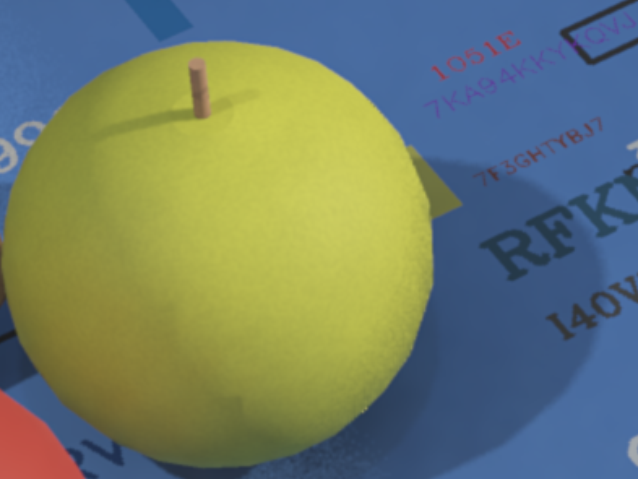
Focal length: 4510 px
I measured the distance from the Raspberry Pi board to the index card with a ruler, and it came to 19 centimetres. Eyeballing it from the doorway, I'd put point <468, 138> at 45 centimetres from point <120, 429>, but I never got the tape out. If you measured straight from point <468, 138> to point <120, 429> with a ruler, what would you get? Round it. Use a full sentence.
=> From point <468, 138> to point <120, 429> it is 10 centimetres.
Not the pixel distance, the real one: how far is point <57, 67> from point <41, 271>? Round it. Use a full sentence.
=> Point <57, 67> and point <41, 271> are 10 centimetres apart.
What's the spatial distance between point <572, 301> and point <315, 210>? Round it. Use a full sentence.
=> A straight line from point <572, 301> to point <315, 210> would be 7 centimetres long.
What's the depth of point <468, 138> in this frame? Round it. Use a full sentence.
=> The depth at point <468, 138> is 73 centimetres.
